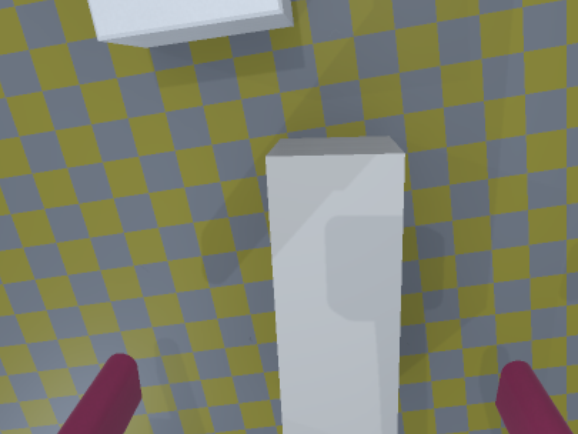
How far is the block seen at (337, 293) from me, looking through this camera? 0.12 m
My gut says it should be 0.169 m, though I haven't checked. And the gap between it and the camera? 0.12 m
